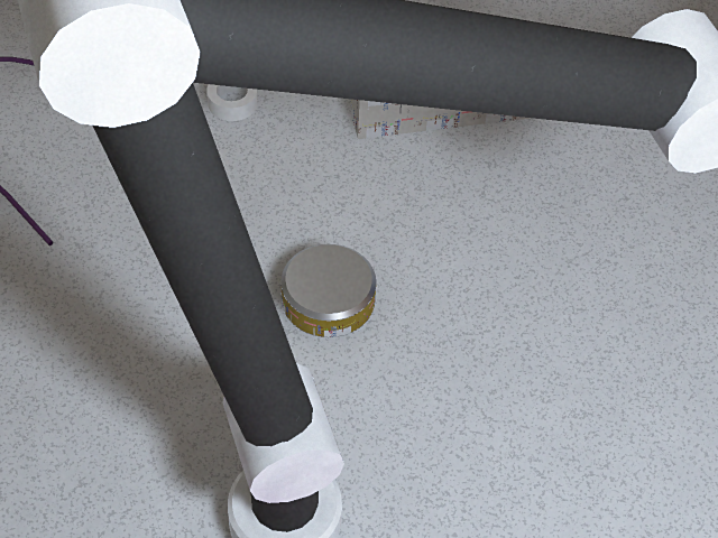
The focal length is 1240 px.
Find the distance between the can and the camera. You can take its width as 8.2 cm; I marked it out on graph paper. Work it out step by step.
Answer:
Real span = 8.2 cm (as stated)
Edges: (282, 290), (375, 290)
Span in pixels = 375 - 282 = 93 px
Depth = focal length * real span / span in pixels = 1240 * 8.2 / 93 = 109.3 cm
